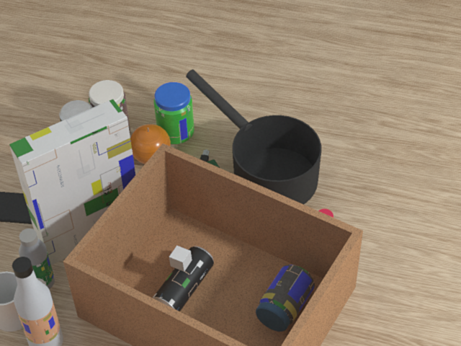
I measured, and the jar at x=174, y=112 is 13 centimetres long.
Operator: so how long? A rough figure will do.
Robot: 13 centimetres
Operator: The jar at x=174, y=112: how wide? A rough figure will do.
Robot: ~8 centimetres
